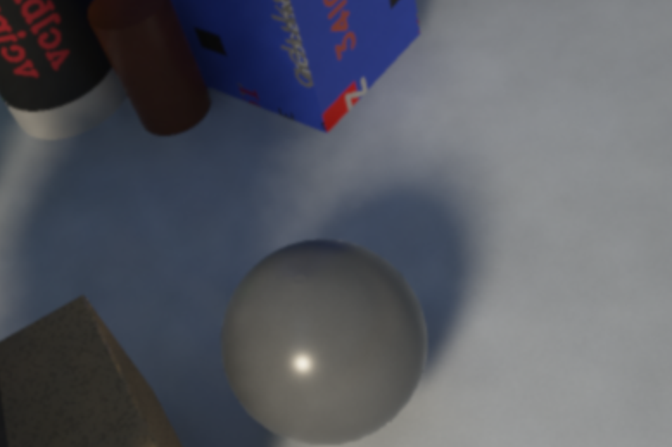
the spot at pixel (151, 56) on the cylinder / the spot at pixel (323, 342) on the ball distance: 16 centimeters.
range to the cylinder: 32 centimeters.
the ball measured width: 5.4 centimeters.
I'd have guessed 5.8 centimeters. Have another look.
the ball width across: 5.4 centimeters.
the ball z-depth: 21.5 centimeters.
